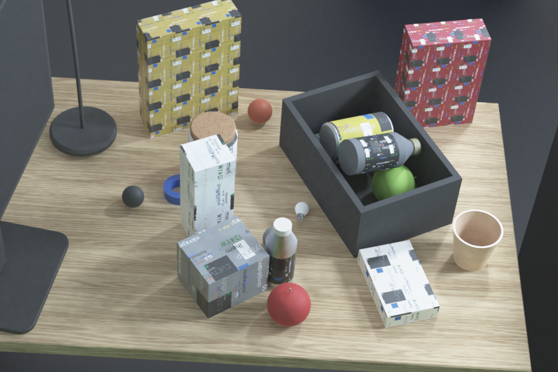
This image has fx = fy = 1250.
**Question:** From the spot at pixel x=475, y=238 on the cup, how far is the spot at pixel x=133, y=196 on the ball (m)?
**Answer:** The distance from the spot at pixel x=475, y=238 on the cup to the spot at pixel x=133, y=196 on the ball is 0.61 m.

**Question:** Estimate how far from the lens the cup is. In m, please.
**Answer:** The depth at the cup is 2.2 m.

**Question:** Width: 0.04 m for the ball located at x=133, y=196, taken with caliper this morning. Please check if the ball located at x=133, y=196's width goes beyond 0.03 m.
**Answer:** Yep.

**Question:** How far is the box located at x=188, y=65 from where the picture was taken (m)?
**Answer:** Measured from the camera, the box located at x=188, y=65 is 2.36 m away.

